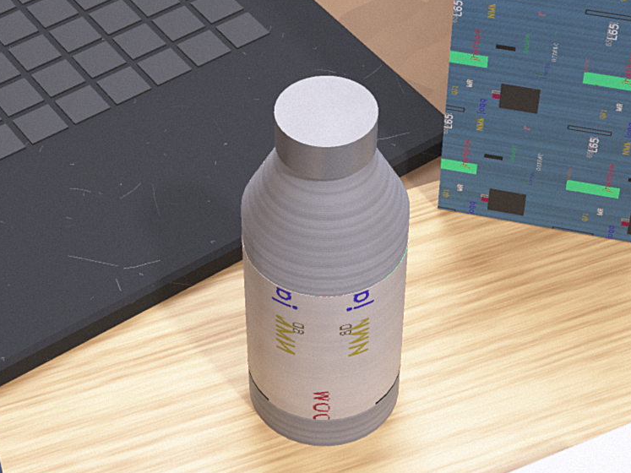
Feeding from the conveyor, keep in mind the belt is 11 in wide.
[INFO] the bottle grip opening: 2 in
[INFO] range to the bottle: 19.7 in
